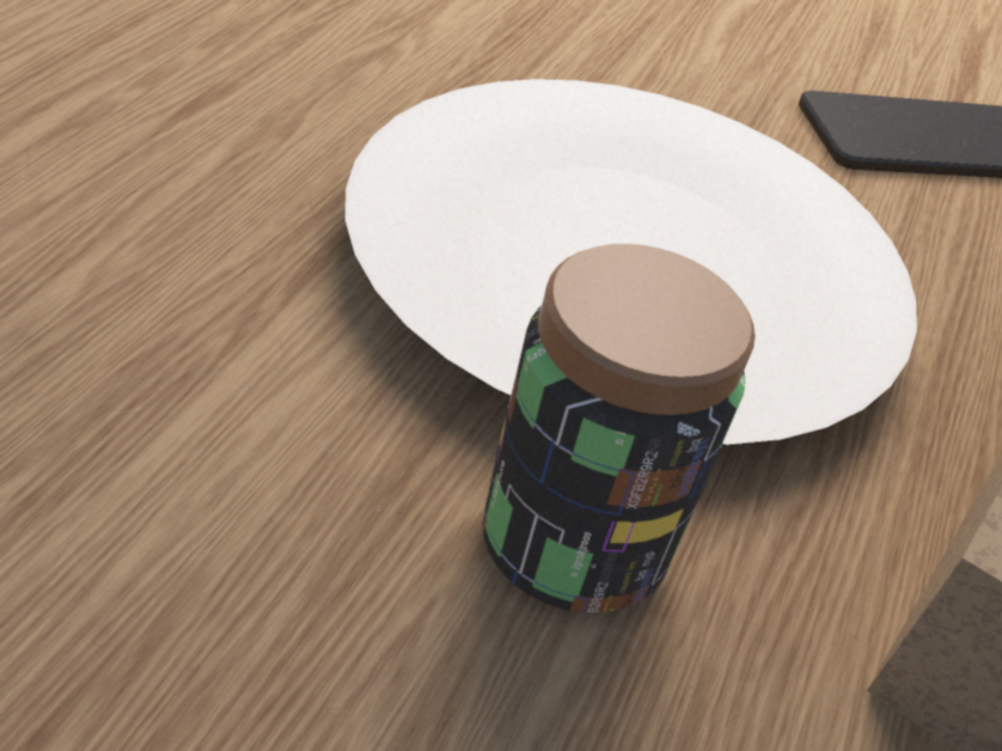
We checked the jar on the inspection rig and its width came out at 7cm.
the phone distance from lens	72cm
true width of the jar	7cm
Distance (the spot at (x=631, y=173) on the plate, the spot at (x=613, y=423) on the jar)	32cm
